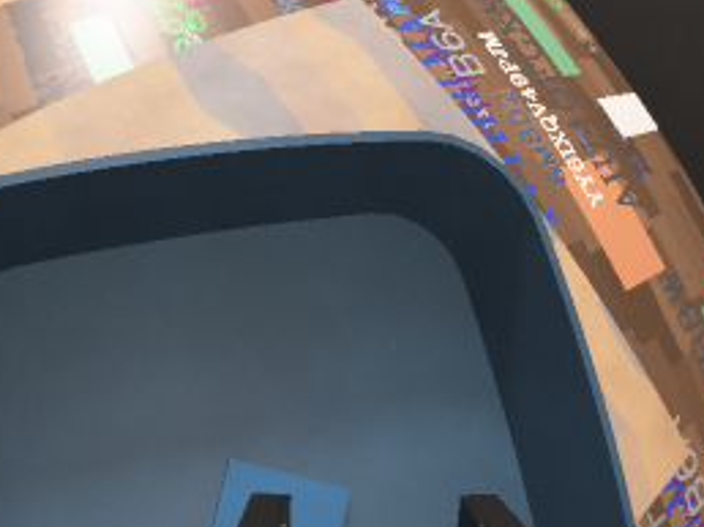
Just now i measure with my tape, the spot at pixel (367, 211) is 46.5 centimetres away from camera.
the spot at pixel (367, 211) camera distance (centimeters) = 46.5
